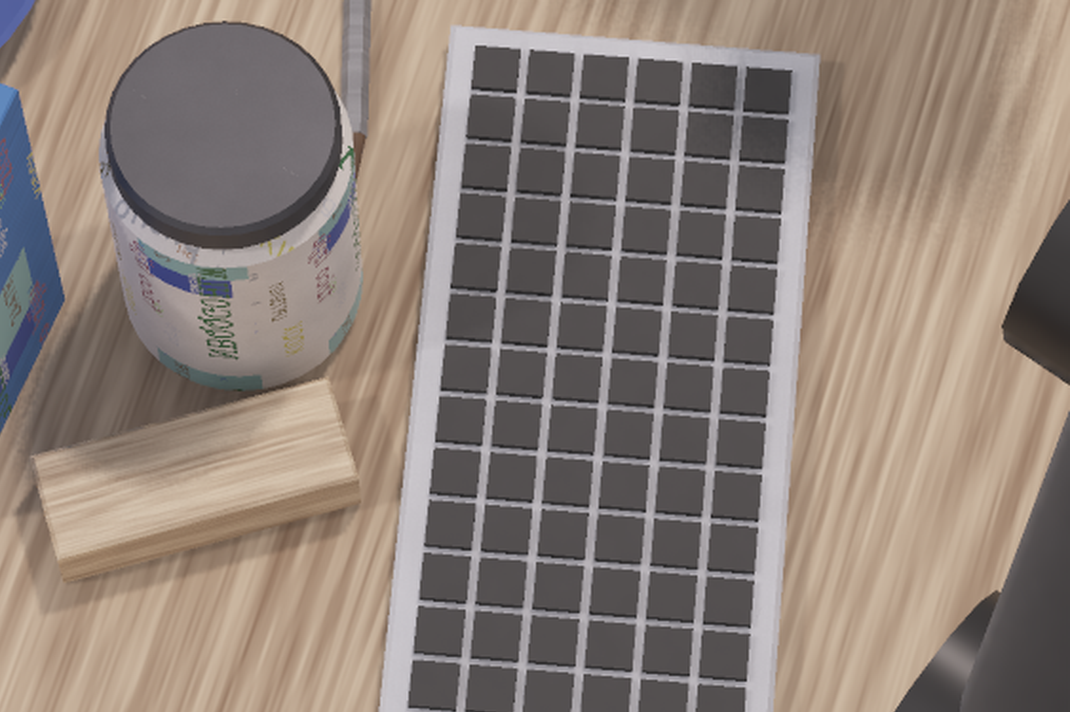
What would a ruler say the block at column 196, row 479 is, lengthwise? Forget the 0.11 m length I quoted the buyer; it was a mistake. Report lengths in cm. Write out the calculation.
Depth ~ 153.5 cm
Edges: (46, 519), (347, 438)
Size in the image = sqrt((347 - 46)**2 + (519 - 438)**2) = 312 px
Focal length ~ 4580 px
True size = depth * size in the image / focal length = 153.5 * 312 / 4580 = 10.5 cm
